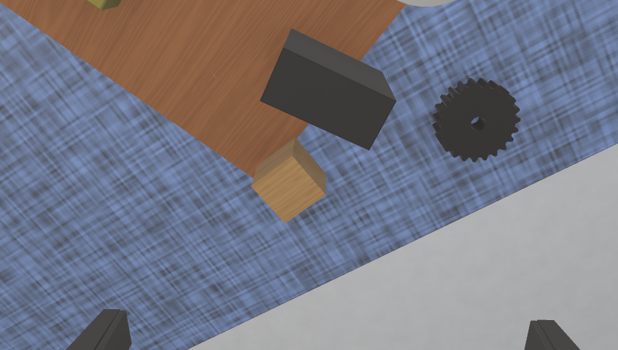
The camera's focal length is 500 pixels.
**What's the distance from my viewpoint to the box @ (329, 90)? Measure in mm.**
Approx. 263 mm

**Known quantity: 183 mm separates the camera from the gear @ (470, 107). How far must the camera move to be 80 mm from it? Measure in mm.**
103 mm

